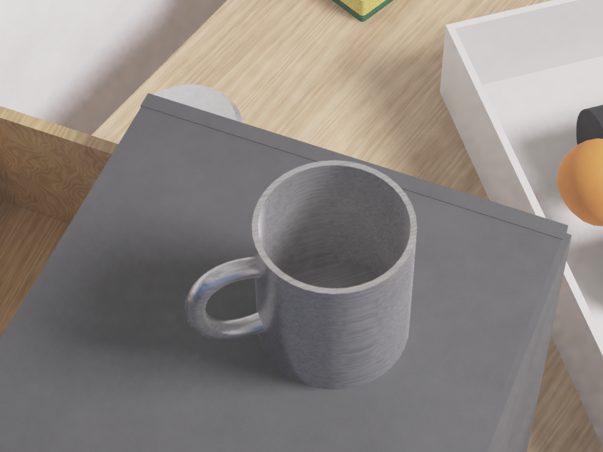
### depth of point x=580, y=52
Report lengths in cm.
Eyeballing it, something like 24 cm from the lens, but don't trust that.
129.9

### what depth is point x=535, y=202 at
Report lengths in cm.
113.9

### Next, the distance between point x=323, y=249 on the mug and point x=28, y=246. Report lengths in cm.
24.9

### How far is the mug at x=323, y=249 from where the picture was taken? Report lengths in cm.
87.2

